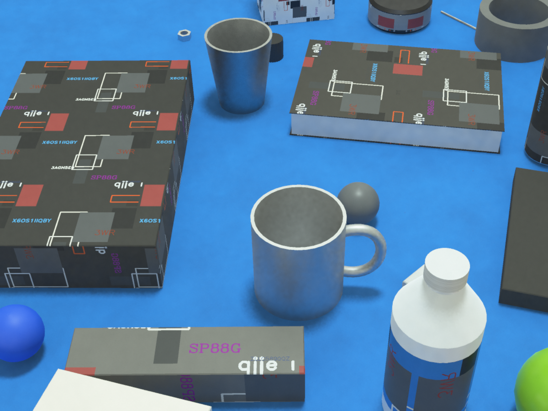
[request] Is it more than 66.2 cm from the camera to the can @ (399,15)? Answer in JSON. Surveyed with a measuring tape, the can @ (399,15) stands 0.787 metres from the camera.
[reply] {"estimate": true}
